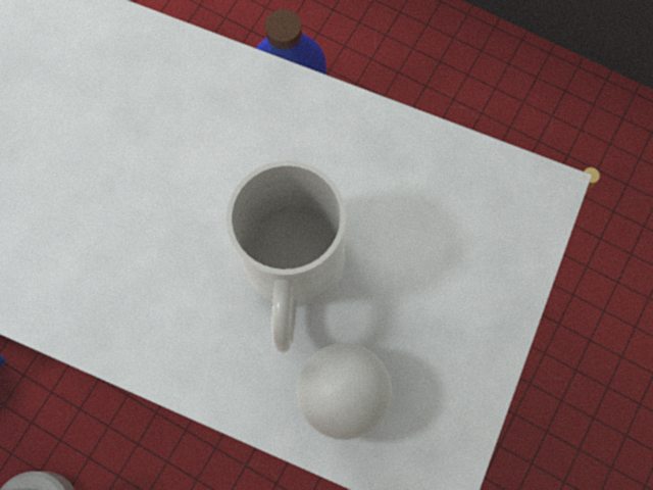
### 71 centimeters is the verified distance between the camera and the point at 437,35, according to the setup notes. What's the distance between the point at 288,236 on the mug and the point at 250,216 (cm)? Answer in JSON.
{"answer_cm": 3.2}

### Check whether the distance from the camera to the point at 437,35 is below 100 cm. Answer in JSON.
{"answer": true}

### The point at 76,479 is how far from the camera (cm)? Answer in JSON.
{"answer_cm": 60.8}

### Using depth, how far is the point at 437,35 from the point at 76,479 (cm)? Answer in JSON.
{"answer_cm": 48.1}

